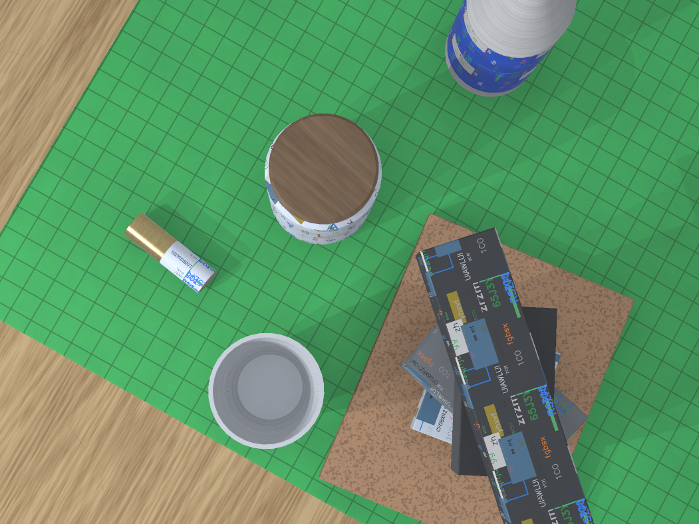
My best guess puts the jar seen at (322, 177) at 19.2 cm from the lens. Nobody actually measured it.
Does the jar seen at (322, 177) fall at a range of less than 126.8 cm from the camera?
yes
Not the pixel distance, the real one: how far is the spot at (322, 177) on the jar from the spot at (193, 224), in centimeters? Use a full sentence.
The segment joining the spot at (322, 177) on the jar and the spot at (193, 224) has a length of 16.7 cm.
